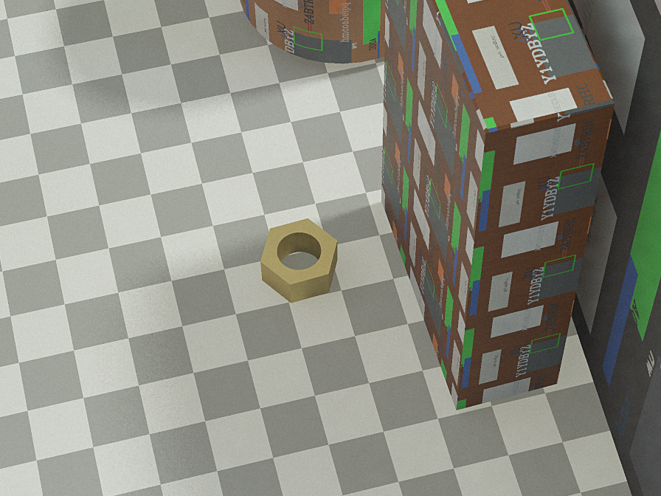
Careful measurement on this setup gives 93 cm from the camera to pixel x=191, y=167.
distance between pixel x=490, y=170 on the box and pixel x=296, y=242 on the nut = 22.8 cm
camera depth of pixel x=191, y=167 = 93 cm
